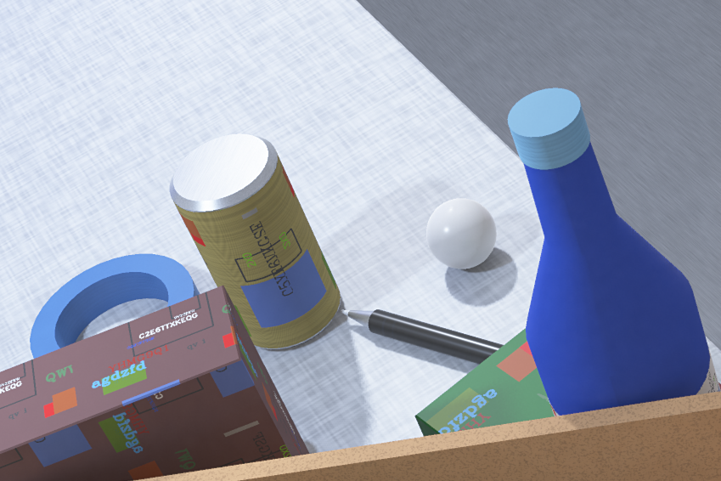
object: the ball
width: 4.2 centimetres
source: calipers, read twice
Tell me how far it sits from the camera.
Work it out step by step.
Physical size ≈ 4.2 cm (as stated)
Edges: (426, 233), (496, 233)
Apparent size = 496 - 426 = 70 px
Focal length ≈ 1940 px
Depth = focal length × physical size / apparent size = 1940 × 4.2 / 70 = 116.4 cm
